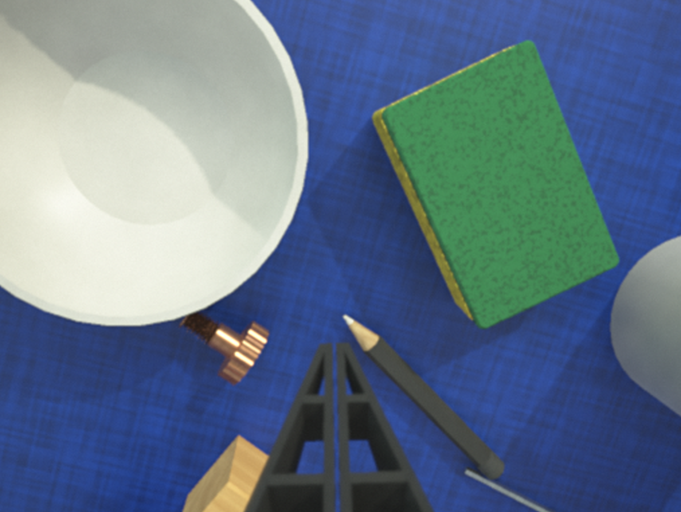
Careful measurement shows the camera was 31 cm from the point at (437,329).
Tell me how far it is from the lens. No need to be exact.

31 cm

